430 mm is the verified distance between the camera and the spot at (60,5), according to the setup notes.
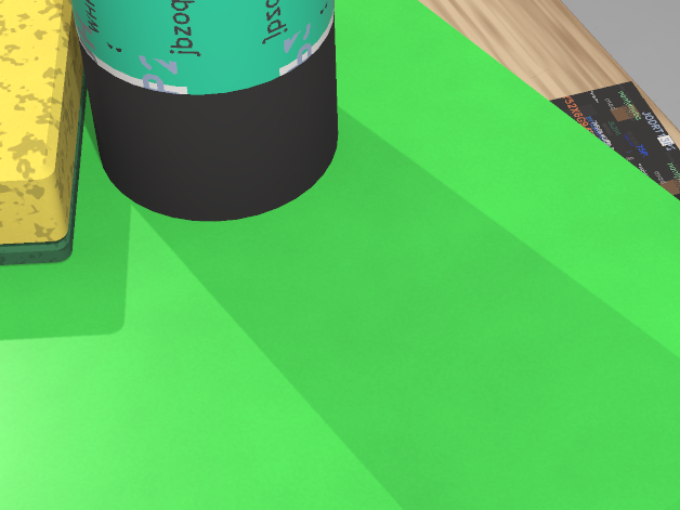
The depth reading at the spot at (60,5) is 430 mm.
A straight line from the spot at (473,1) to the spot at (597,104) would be 142 mm long.
